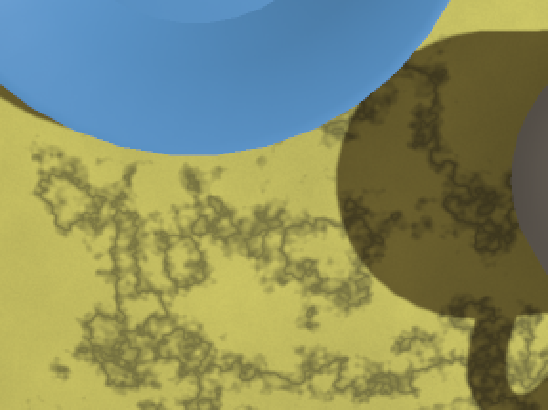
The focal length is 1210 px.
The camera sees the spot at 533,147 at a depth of 33 centimetres.
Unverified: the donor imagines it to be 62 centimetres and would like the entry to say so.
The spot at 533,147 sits 33 centimetres from the camera.
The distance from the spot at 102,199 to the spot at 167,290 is 3 centimetres.
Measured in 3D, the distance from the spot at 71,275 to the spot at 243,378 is 6 centimetres.
